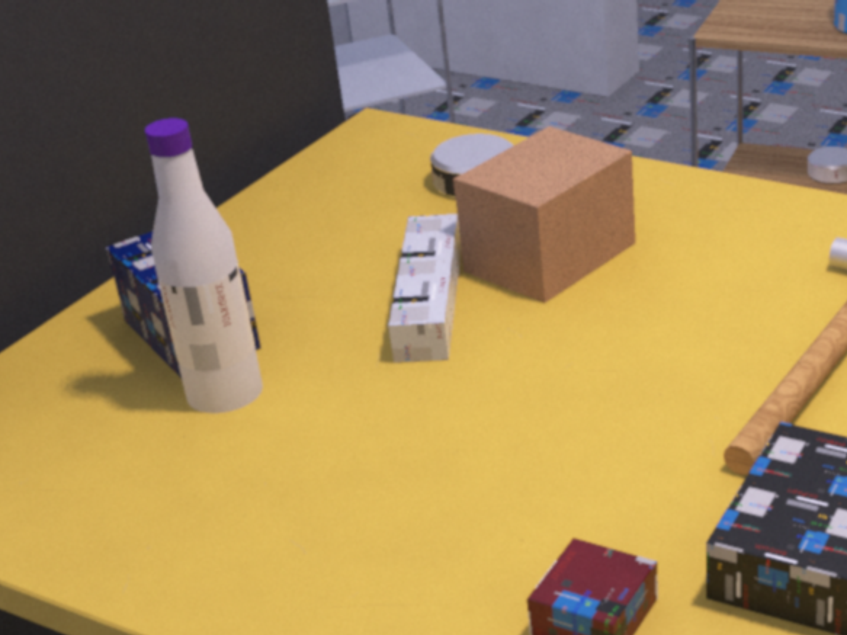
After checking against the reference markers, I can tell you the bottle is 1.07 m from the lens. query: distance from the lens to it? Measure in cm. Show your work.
Depth = 107.0 cm (from the question)
So the depth is 107.0 cm.
